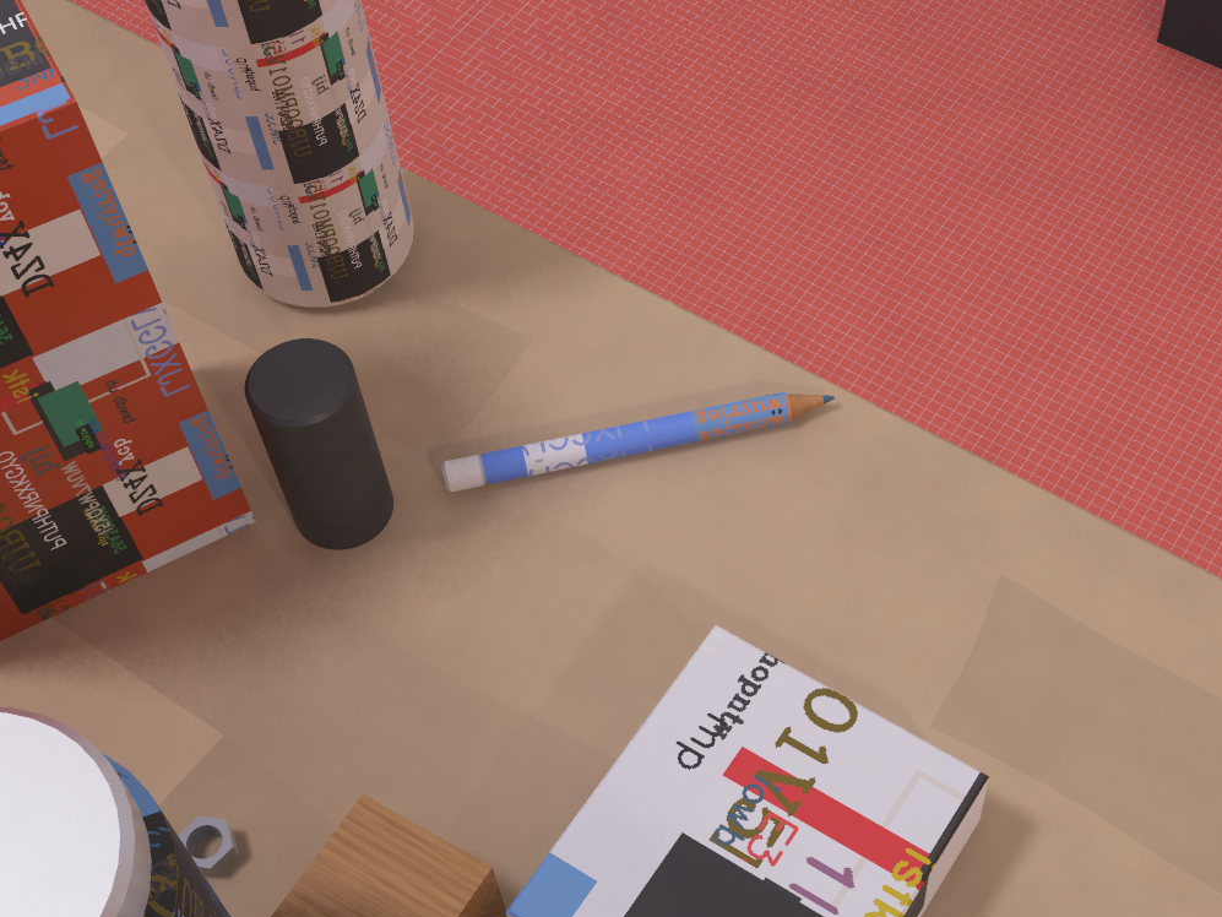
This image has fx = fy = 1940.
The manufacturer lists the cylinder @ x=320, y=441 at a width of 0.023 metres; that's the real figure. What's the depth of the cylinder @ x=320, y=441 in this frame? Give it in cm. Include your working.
True span = 2.3 cm (as stated)
Edge pixels: (270, 460), (372, 428)
Span in the image = sqrt((372 - 270)^2 + (460 - 428)^2) = 107 px
Depth = focal length * true span / span in the image = 1940 * 2.3 / 107 = 41.7 cm
